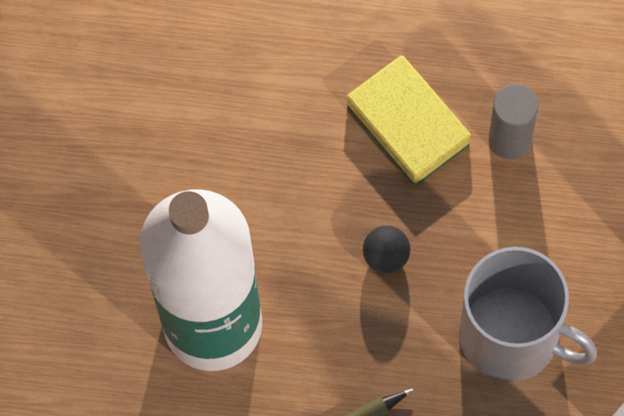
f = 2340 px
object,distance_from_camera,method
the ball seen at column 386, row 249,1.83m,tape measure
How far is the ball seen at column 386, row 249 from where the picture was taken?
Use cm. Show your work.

Depth ≈ 183.0 cm, as given
No estimate is needed, so the answer is 183.0 cm.
